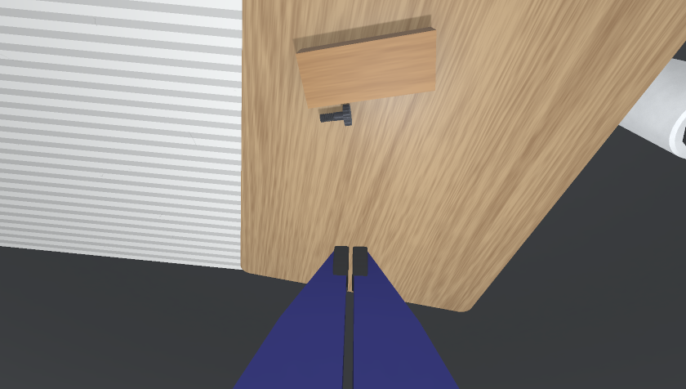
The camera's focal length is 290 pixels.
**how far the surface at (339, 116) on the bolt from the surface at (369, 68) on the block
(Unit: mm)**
64 millimetres.

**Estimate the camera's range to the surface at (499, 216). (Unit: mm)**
419 millimetres.

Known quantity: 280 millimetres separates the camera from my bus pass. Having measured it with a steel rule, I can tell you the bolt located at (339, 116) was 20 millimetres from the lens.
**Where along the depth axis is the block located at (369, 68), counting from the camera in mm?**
289 millimetres.

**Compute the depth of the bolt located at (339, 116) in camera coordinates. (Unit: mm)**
Roughly 332 millimetres. The 20 millimetres figure must have the wrong number or unit.

